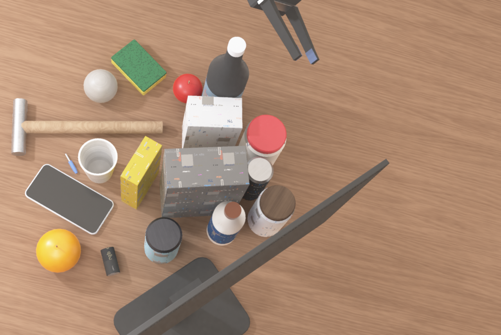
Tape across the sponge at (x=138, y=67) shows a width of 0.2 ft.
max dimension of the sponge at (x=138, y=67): 0.3 ft
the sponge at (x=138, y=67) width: 0.2 ft
